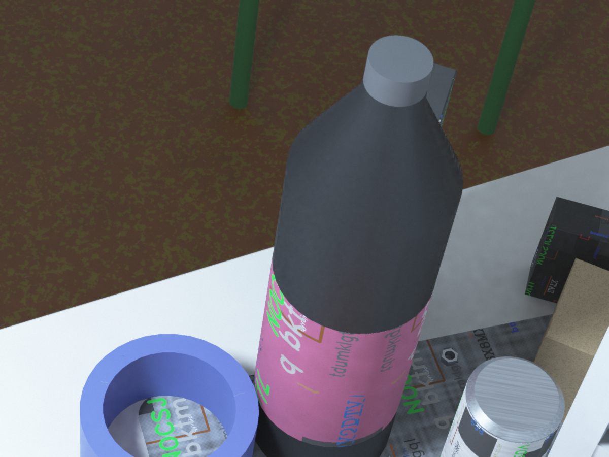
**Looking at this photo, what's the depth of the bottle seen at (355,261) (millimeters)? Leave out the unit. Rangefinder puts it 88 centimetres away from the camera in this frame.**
880

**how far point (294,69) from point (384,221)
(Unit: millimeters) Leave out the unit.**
1974

